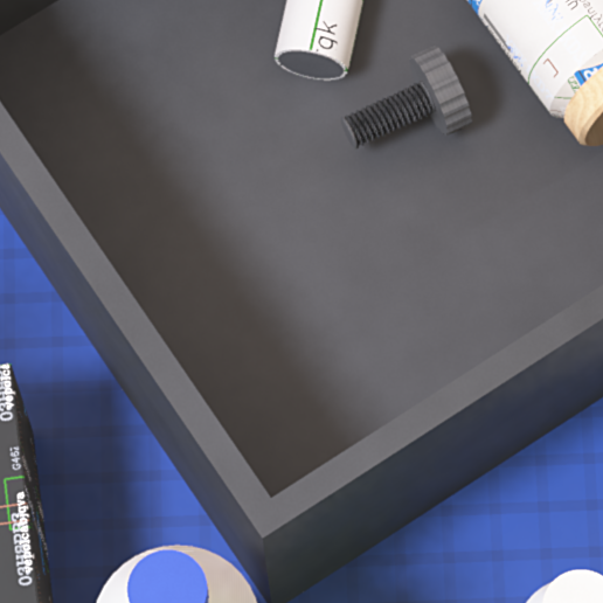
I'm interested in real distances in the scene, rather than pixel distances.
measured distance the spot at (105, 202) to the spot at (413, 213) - 14 centimeters
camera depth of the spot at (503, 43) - 167 centimeters
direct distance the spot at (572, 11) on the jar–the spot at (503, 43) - 4 centimeters
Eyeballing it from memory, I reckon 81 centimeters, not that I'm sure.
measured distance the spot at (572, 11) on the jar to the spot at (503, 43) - 4 centimeters
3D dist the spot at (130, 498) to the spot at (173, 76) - 19 centimeters
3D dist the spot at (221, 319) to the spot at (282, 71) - 12 centimeters
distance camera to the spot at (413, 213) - 168 centimeters
